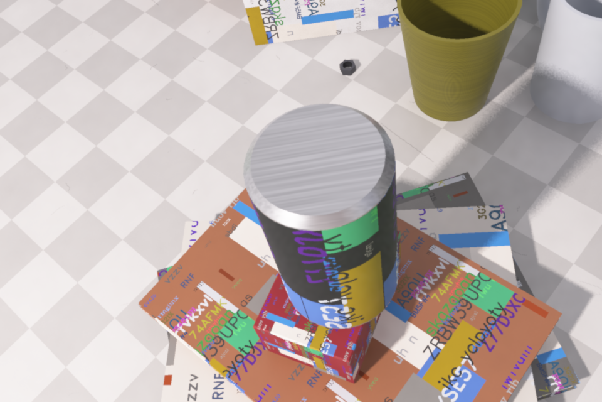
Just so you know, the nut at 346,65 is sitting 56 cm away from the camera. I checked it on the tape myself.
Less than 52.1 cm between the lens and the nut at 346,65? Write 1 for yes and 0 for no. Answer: 0
